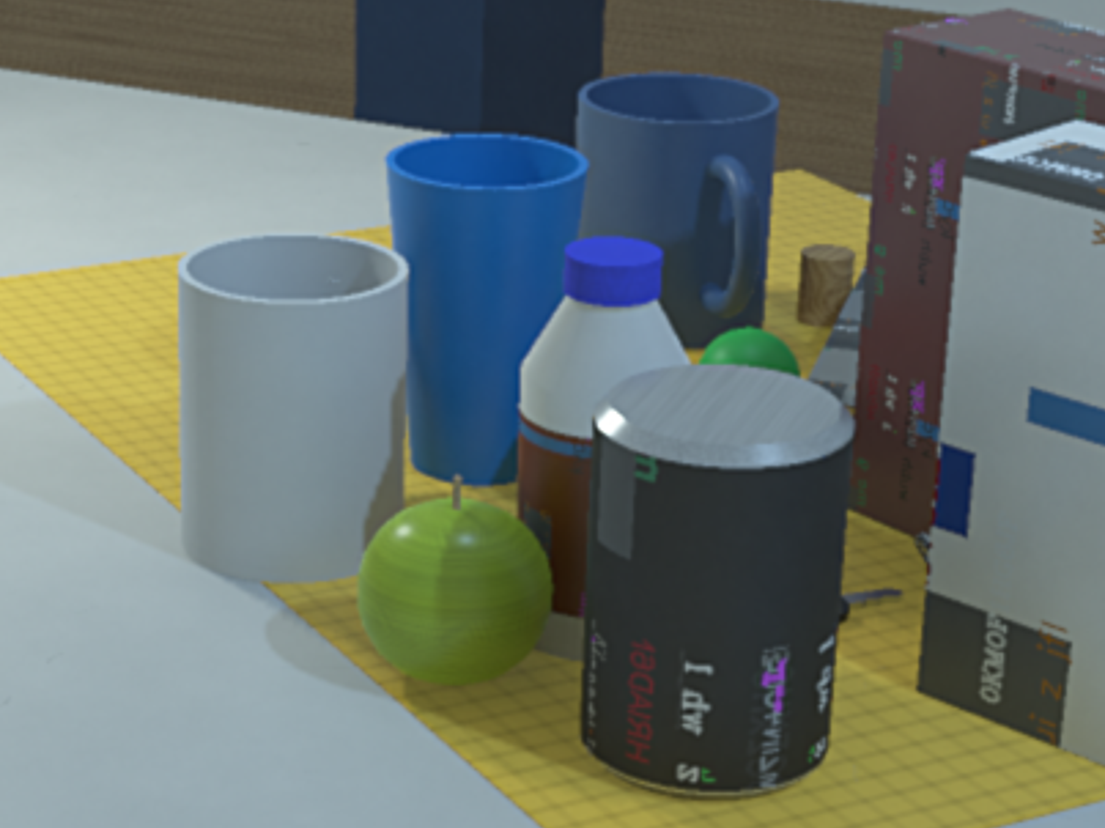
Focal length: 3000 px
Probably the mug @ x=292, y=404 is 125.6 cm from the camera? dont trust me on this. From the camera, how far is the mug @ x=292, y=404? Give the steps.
Actual span ≈ 12.4 cm
Edge pixels: (293, 234), (293, 582)
Span in the image = 582 - 234 = 348 px
Distance from the camera = focal length × actual span / span in the image = 3000 × 12.4 / 348 = 106.9 cm
